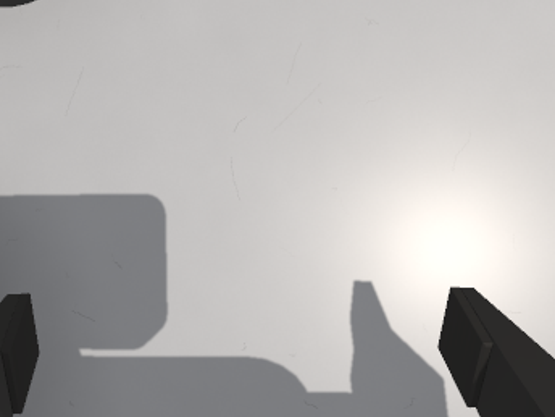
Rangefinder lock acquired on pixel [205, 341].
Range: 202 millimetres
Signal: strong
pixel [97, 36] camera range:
209 millimetres
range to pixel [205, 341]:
202 millimetres
